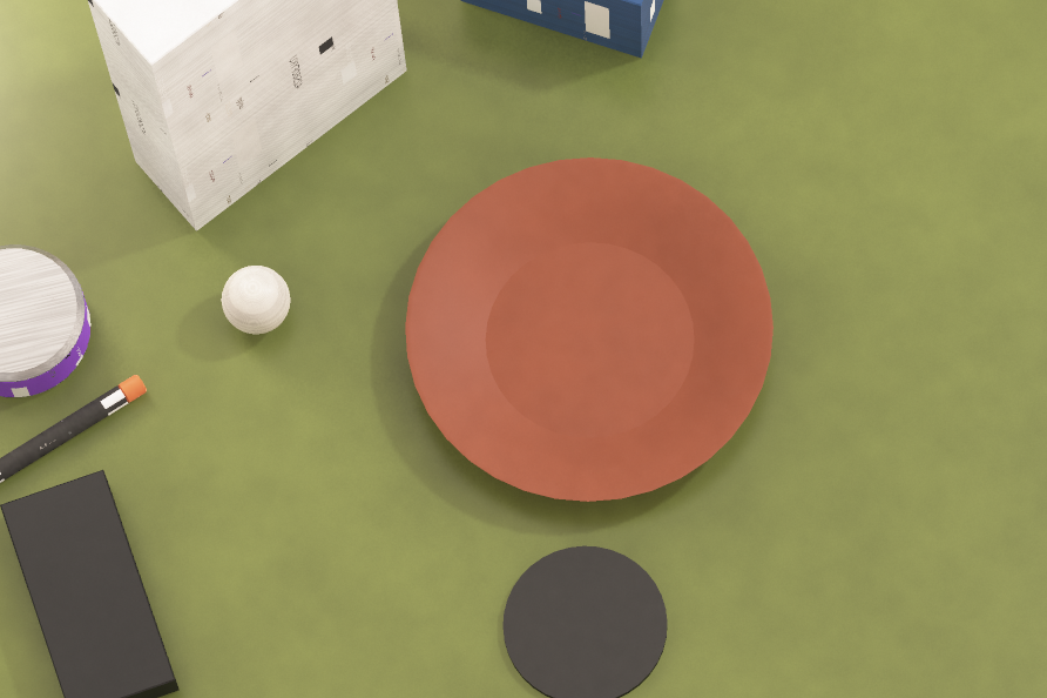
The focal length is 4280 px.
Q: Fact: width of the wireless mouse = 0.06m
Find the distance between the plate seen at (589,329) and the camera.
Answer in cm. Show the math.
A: Actual size ≈ 21.2 cm
Edges: (406, 344), (771, 314)
Size in the image = √((771 - 406)² + (344 - 314)²) = 366 px
Depth = focal length × actual size / size in the image = 4280 × 21.2 / 366 = 247.9 cm
